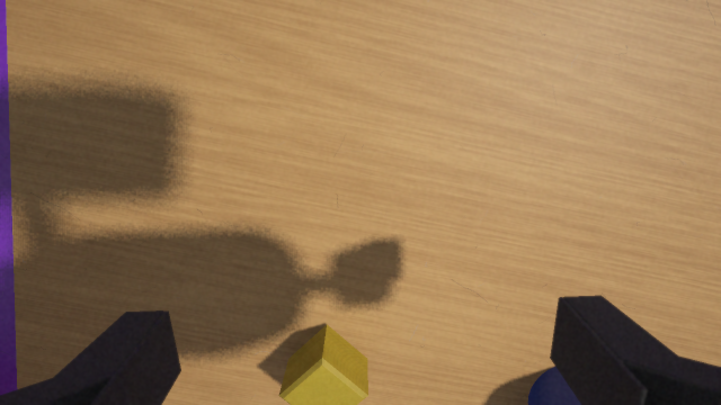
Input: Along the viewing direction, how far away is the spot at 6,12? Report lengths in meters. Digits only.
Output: 0.13
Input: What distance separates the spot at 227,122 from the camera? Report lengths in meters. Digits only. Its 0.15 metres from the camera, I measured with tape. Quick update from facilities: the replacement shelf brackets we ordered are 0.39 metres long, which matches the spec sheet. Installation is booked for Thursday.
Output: 0.15
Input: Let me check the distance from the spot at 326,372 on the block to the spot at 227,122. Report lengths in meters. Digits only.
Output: 0.1
